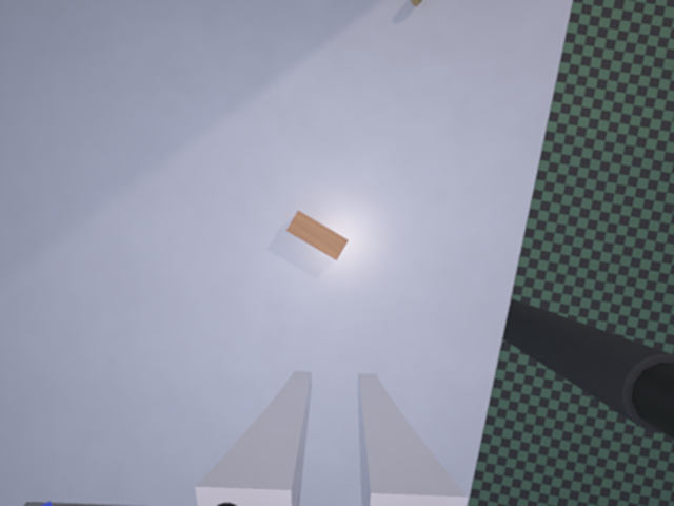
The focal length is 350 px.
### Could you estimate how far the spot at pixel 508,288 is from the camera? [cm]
Approximately 40.5 centimeters.

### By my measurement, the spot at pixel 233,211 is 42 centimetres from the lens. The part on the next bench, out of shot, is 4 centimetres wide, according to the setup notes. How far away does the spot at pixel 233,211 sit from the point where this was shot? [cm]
42 centimeters.

